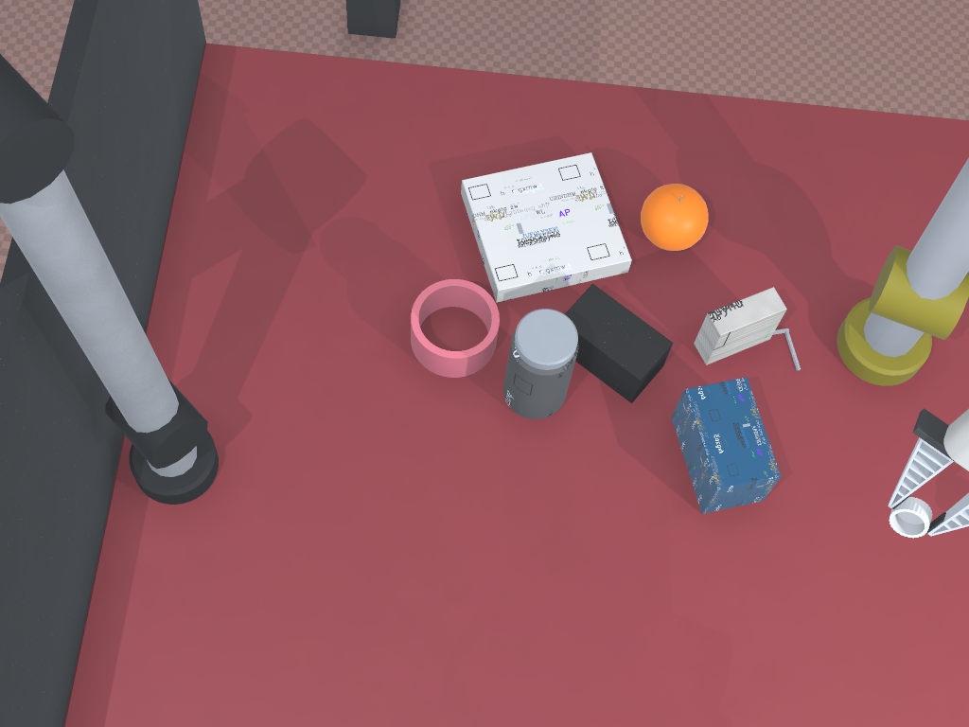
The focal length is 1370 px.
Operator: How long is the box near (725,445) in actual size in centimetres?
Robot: 12.5 cm.
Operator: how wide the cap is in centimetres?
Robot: 2.9 cm.
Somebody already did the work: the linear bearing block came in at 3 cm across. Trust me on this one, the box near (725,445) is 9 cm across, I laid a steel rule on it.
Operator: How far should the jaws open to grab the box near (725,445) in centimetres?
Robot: 9 cm.
